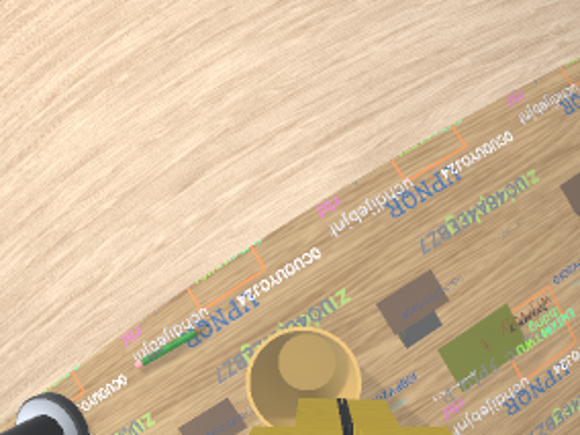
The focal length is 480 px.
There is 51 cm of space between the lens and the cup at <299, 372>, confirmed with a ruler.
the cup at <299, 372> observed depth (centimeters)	51
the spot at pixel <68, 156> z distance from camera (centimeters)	170.7
